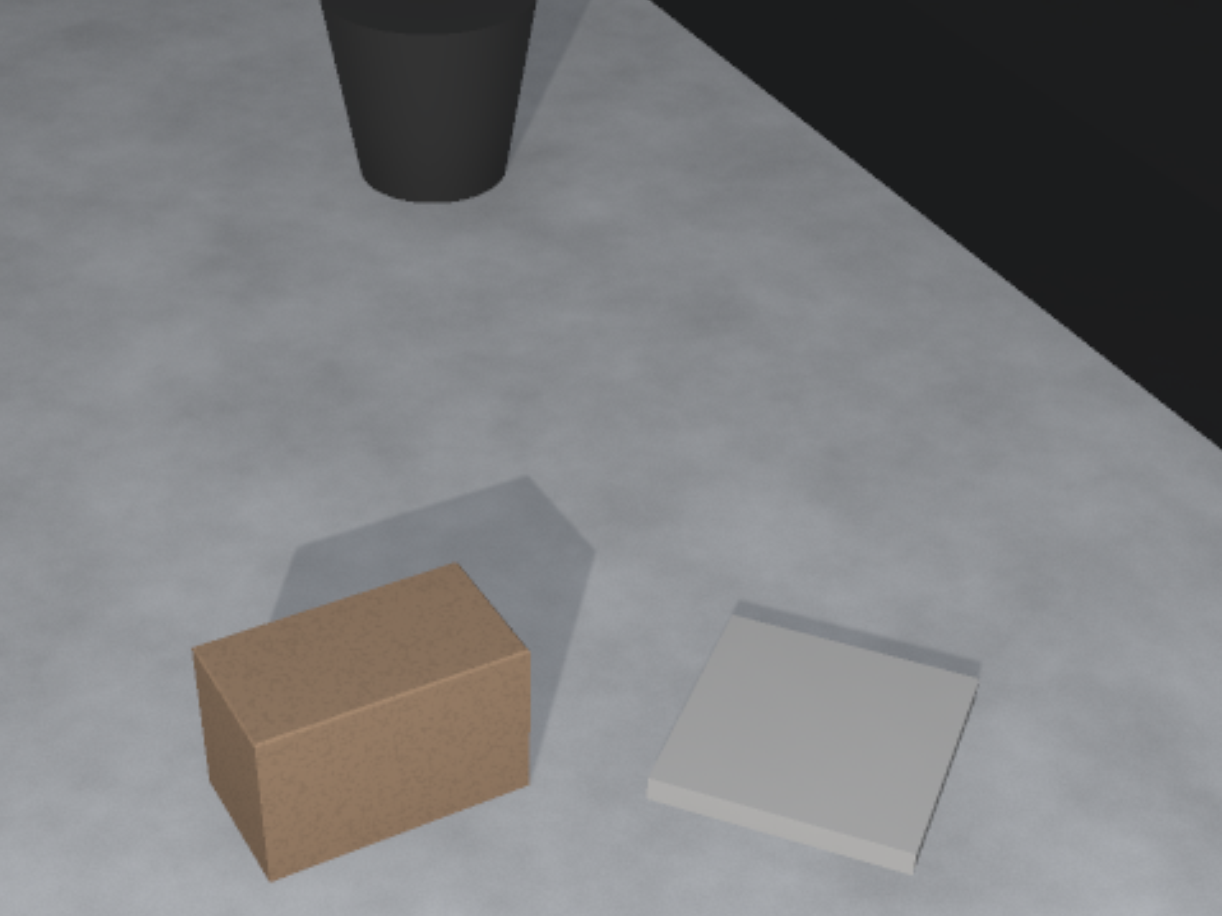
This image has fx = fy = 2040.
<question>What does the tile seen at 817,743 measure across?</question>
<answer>8.7 centimeters</answer>
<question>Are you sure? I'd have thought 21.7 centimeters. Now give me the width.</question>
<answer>8.7 centimeters</answer>
